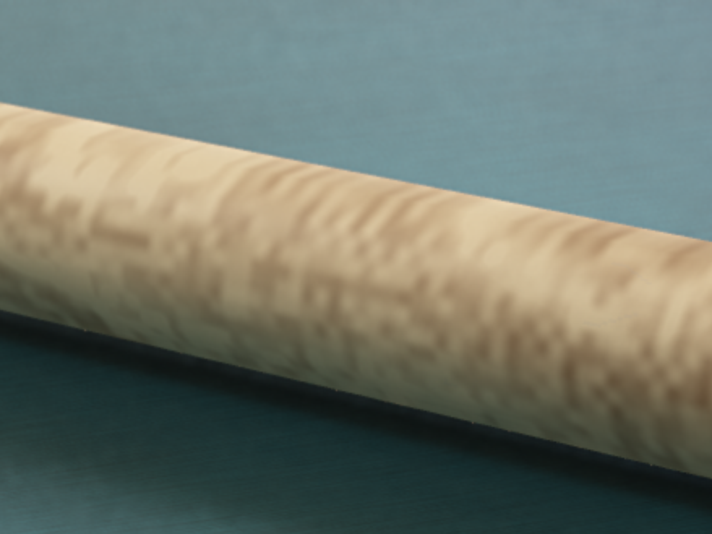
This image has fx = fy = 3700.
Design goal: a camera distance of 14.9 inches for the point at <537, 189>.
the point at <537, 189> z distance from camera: 19.9 inches
